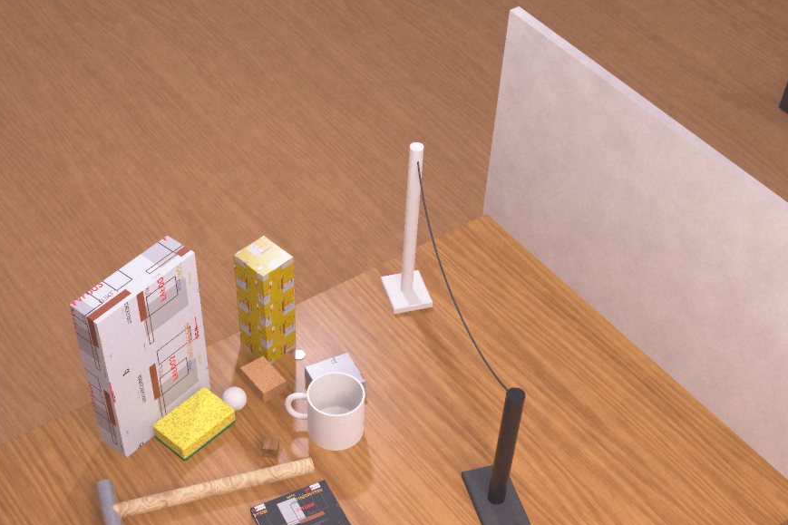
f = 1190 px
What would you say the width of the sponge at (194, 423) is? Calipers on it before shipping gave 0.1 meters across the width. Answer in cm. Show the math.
Physical span = 10.0 cm (as stated)
There's nothing to calculate: the width is 10.0 cm.
